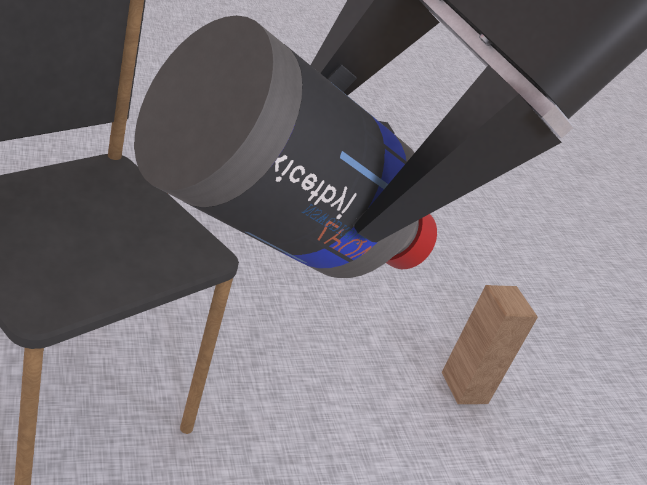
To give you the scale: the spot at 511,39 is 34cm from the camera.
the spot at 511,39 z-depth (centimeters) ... 34
